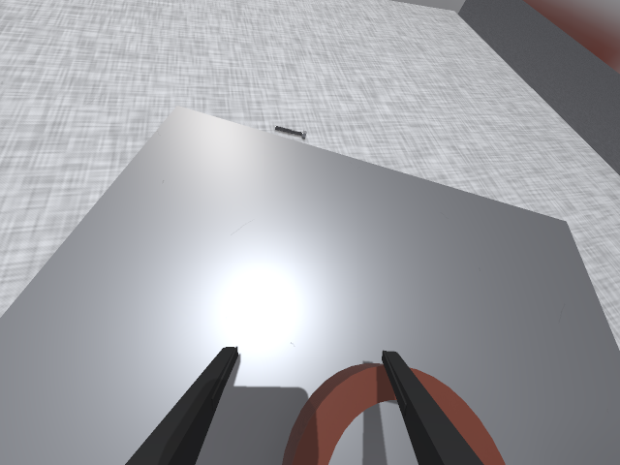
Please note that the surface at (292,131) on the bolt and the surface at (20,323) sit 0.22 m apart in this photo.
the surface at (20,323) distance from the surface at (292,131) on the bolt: 0.22 m
